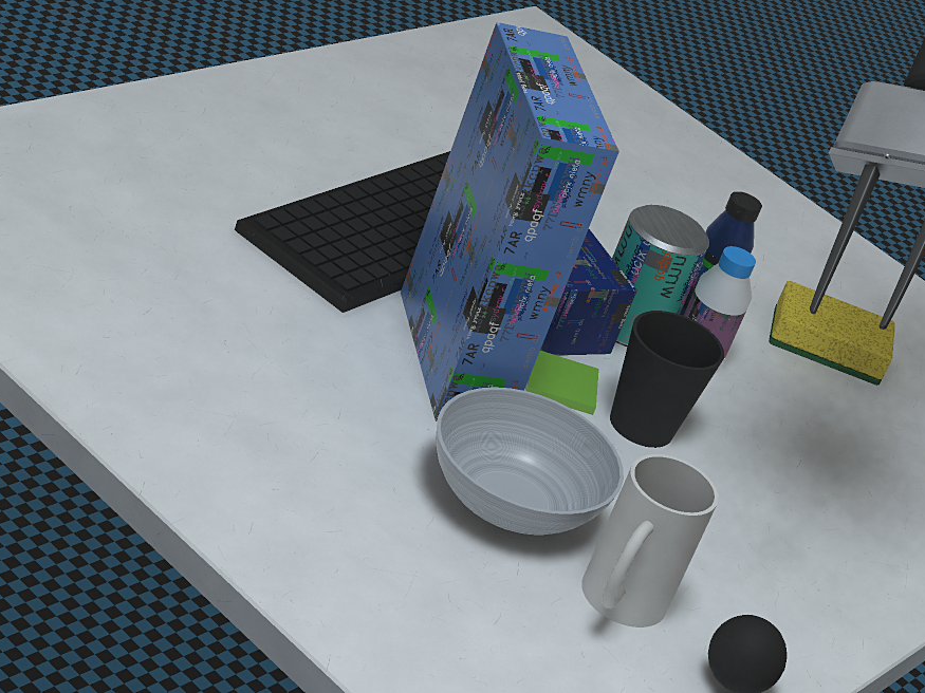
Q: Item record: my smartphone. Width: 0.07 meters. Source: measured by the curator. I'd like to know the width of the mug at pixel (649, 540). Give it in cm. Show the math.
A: Depth ~ 158.8 cm
Endpoints: (607, 522), (691, 560)
Apparent size = sqrt((691 - 607)**2 + (560 - 522)**2) = 92 px
Focal length ~ 2200 px
Actual size = depth * apparent size / focal length = 158.8 * 92 / 2200 = 6.6 cm
